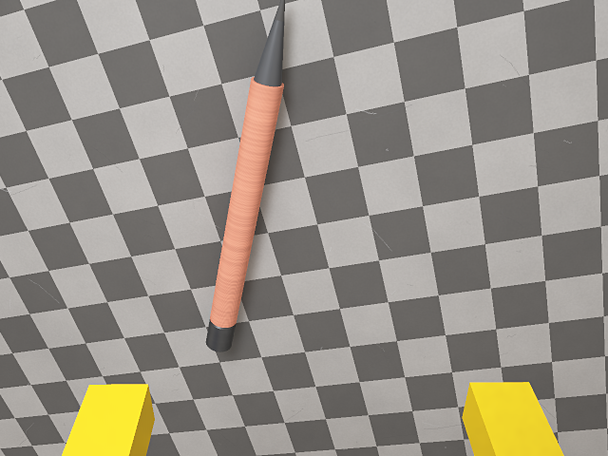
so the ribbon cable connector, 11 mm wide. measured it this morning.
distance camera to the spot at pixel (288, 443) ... 284 mm
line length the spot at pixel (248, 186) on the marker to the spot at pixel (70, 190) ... 77 mm
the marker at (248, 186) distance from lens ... 209 mm
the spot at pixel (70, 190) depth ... 231 mm
